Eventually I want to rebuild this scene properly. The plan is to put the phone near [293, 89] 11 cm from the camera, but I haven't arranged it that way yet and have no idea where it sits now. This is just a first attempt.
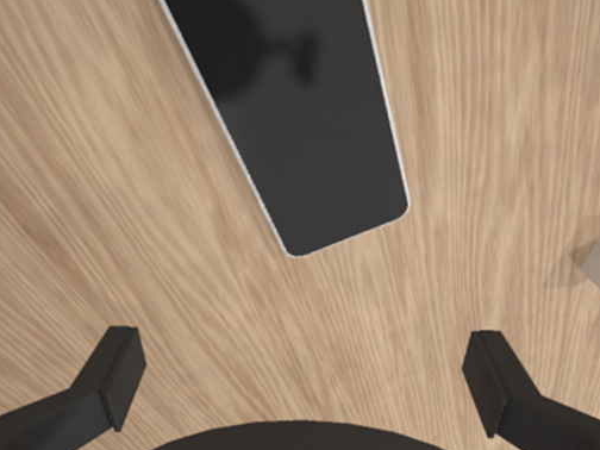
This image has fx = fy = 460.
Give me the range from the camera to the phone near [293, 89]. The camera is separated from the phone near [293, 89] by 20.9 cm.
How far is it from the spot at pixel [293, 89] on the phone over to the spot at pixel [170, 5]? Between the spot at pixel [293, 89] on the phone and the spot at pixel [170, 5], the distance is 6 cm.
